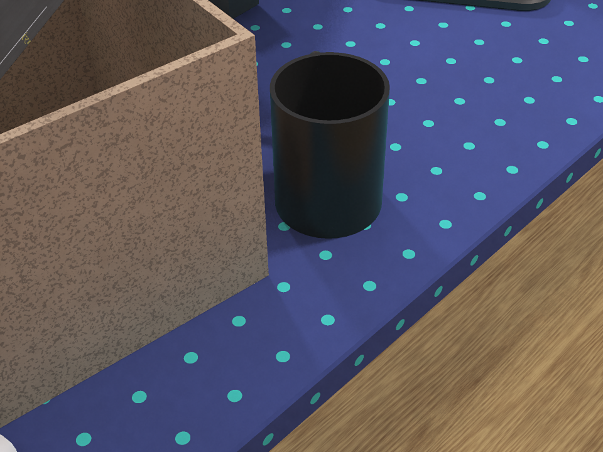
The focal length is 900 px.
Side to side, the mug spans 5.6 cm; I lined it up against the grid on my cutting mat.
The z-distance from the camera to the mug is 42.9 cm.
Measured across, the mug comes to 5.6 cm.
